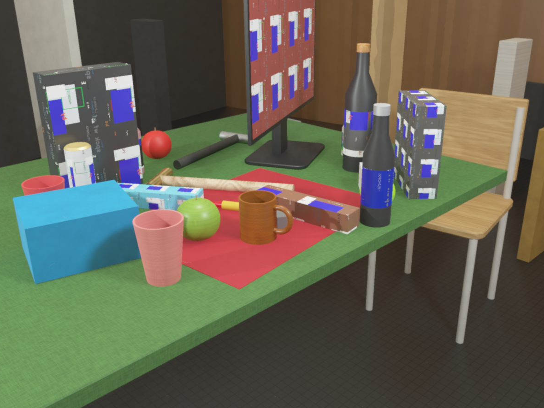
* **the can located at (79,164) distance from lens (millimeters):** 1134
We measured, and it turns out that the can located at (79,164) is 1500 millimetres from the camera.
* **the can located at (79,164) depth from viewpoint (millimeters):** 1500
